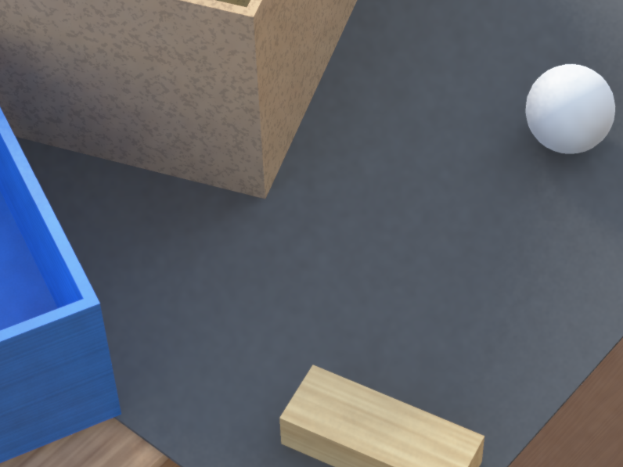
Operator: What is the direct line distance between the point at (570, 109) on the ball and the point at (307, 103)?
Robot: about 13.4 centimeters
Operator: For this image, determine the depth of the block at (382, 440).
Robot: about 74.1 centimeters
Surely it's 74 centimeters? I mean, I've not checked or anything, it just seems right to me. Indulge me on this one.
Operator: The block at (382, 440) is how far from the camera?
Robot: about 74.1 centimeters
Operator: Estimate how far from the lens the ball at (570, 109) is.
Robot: about 83.2 centimeters
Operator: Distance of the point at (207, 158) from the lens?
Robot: about 84.1 centimeters
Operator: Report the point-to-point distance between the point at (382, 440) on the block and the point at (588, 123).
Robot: about 19.5 centimeters
